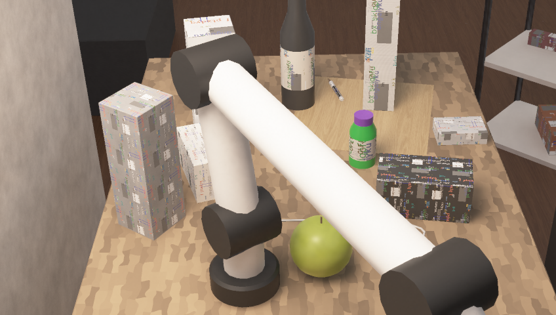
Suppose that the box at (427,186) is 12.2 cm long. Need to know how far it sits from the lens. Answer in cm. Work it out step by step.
True span = 12.2 cm (as stated)
Opposite edges: (376, 184), (473, 191)
Apparent span = √((473 - 376)² + (191 - 184)²) = 97 px
Focal length ≈ 830 px
Depth = focal length × true span / apparent span = 830 × 12.2 / 97 = 104.4 cm
